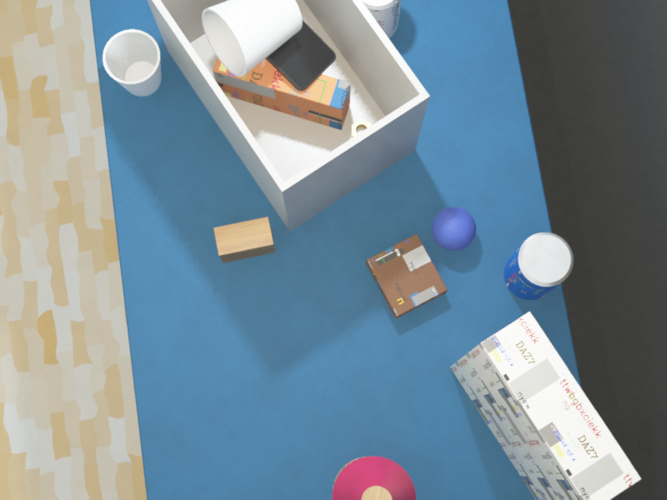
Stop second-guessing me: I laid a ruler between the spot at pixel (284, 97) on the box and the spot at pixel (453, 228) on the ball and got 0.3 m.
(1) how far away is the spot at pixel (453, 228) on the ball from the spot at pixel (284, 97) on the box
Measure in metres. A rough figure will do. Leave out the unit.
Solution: 0.3
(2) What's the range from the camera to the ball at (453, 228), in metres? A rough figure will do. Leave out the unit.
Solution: 1.5
